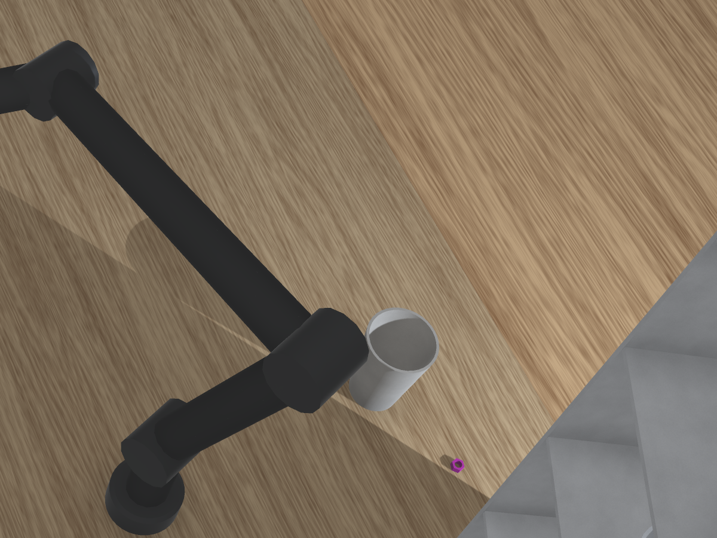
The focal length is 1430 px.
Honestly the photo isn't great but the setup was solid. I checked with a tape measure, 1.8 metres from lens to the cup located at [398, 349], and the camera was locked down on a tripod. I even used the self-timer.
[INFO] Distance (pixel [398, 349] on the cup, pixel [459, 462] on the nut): 0.16 metres.
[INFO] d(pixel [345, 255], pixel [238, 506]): 0.41 metres.
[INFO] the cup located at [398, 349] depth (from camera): 1.8 metres.
